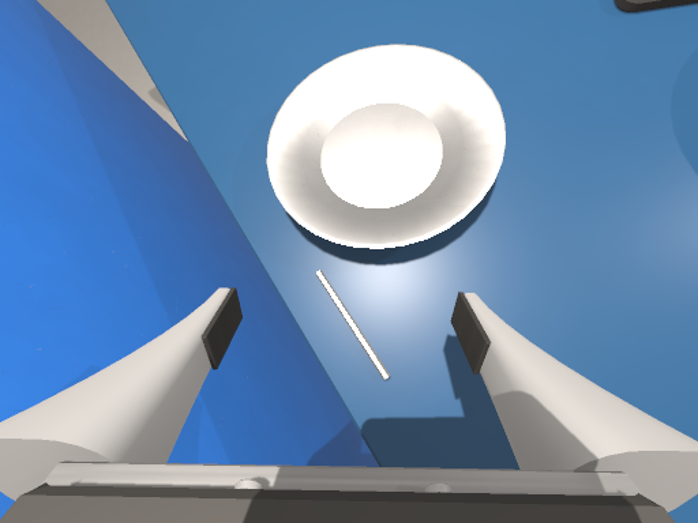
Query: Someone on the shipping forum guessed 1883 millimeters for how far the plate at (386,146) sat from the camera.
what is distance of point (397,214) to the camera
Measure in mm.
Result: 178
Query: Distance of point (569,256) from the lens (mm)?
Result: 163
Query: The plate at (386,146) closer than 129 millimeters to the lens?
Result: No.
